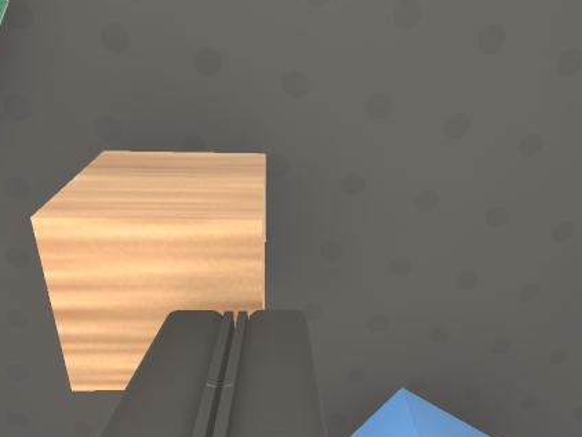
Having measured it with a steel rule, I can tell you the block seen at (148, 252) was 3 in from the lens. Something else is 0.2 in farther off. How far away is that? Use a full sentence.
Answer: It works out to 3.2 in.
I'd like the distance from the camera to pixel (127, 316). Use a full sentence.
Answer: The distance from the camera to pixel (127, 316) is 3.2 in.
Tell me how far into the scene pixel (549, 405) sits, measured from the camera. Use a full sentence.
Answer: Measured from the camera, pixel (549, 405) is 5.6 in away.
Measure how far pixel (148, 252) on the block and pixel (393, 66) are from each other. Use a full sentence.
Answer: From pixel (148, 252) on the block to pixel (393, 66) it is 2.4 in.
